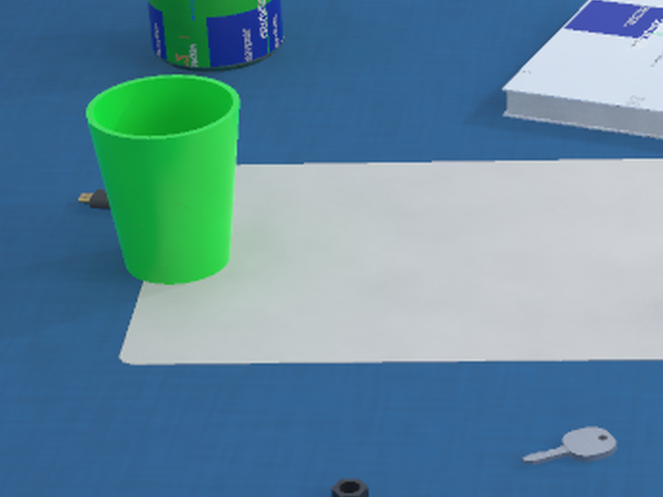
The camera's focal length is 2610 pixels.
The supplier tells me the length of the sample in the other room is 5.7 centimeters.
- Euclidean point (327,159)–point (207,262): 13.6 centimeters.
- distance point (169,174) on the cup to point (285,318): 8.4 centimeters.
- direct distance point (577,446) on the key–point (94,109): 29.4 centimeters.
